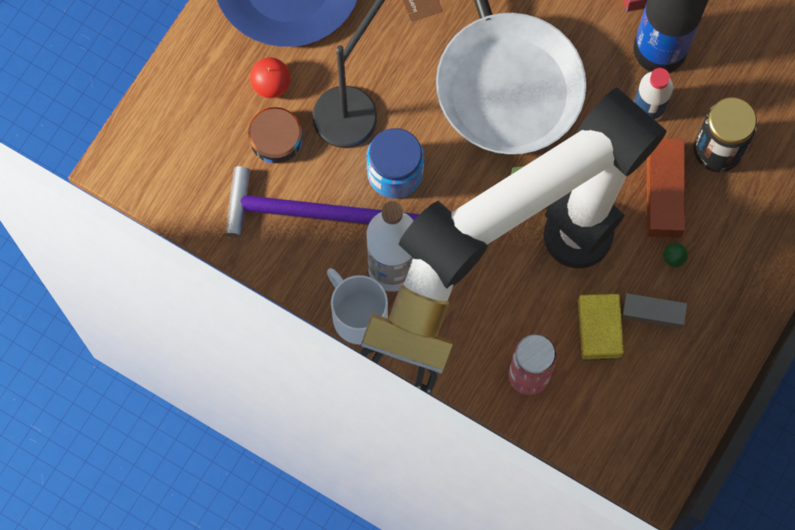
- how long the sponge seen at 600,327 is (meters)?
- Approximately 0.1 m.
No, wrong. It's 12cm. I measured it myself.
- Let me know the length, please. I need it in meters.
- 0.12 m.
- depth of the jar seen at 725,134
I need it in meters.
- Approximately 3.45 m.
